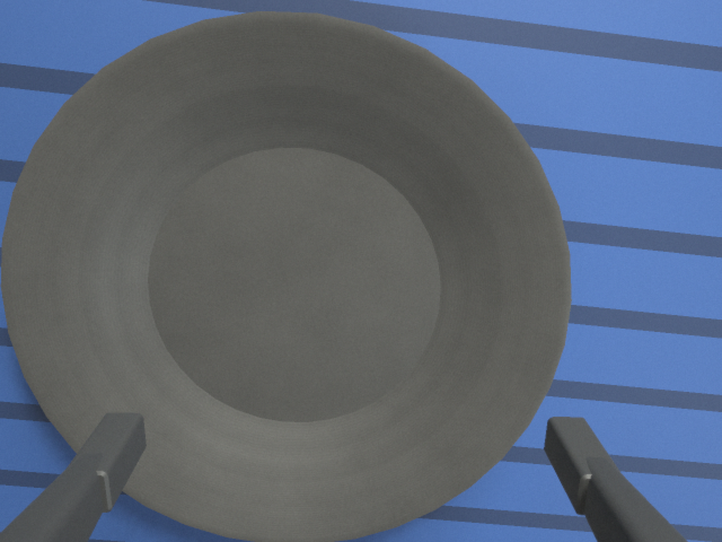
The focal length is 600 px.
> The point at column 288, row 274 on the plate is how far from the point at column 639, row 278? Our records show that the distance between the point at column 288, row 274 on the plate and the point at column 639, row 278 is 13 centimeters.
13 centimeters.
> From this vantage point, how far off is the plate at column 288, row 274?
Approximately 21.7 centimeters.
